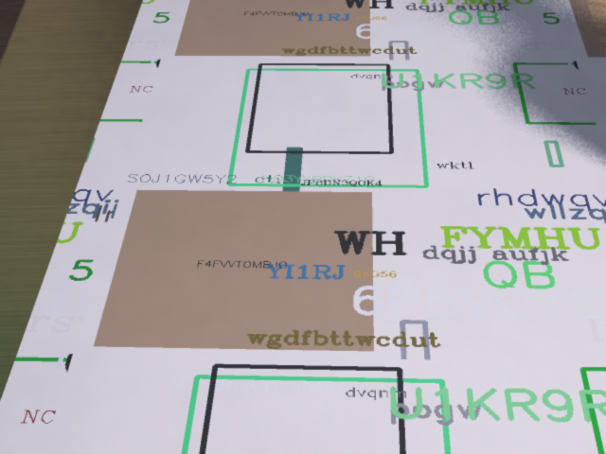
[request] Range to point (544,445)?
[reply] 0.29 metres
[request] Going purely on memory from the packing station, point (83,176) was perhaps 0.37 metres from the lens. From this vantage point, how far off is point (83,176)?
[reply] 0.394 metres
